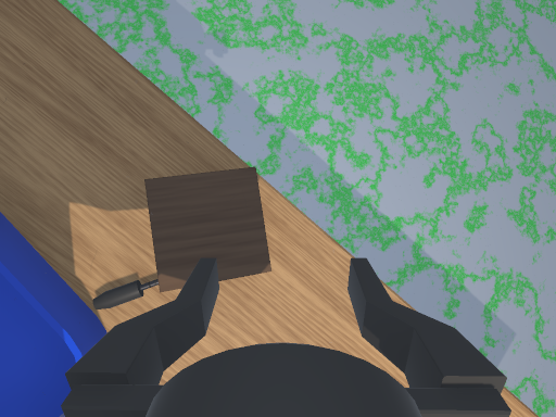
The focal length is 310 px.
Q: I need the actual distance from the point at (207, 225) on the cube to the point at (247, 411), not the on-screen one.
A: Roughly 0.109 metres
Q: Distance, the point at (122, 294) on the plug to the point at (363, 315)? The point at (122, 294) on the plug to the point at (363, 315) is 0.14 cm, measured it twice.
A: About 0.14 metres, going by the photo. Is 0.14 cm a typo?
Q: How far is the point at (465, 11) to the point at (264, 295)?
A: Roughly 1.4 metres
